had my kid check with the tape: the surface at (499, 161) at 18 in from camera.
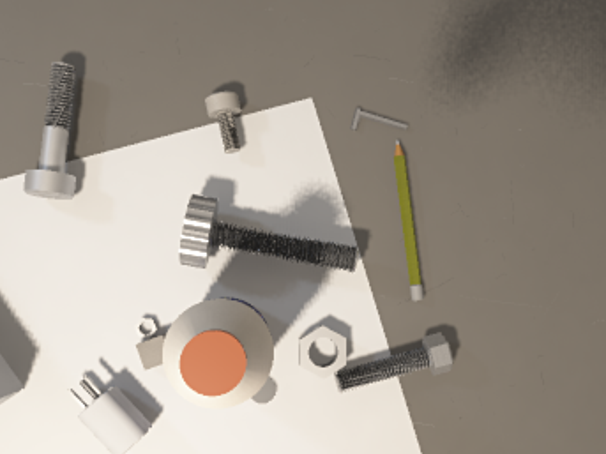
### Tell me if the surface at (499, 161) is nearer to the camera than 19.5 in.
yes

